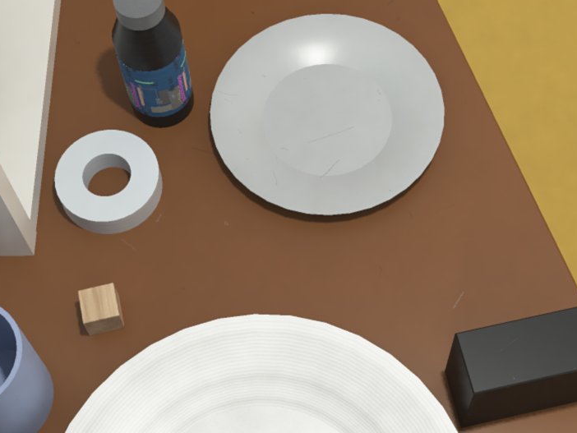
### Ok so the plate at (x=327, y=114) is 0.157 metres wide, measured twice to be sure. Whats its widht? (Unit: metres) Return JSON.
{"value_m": 0.157}

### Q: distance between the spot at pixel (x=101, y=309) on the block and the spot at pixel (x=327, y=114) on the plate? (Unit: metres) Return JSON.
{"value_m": 0.205}

